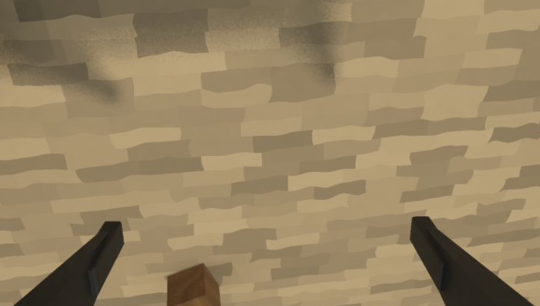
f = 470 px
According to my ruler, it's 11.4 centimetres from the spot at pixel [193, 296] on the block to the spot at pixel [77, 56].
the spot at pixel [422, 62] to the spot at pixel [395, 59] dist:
1.1 centimetres
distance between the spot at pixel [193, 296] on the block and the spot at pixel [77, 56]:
11.4 centimetres
